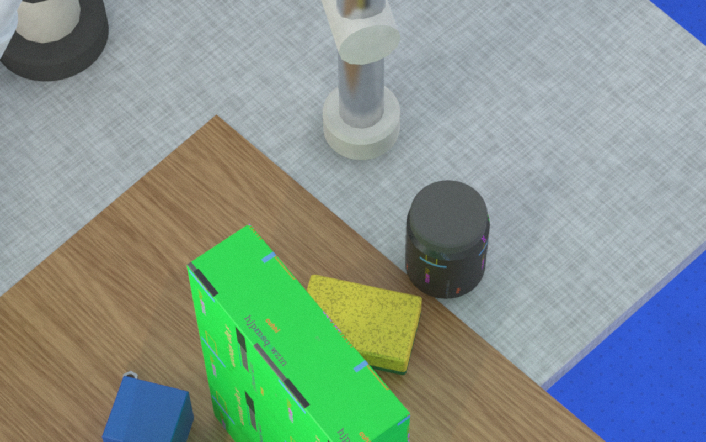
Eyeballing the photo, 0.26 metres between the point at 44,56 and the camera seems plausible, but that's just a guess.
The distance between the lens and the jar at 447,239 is 1.59 metres.
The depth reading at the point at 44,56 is 1.77 metres.
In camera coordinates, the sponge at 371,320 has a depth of 1.63 metres.
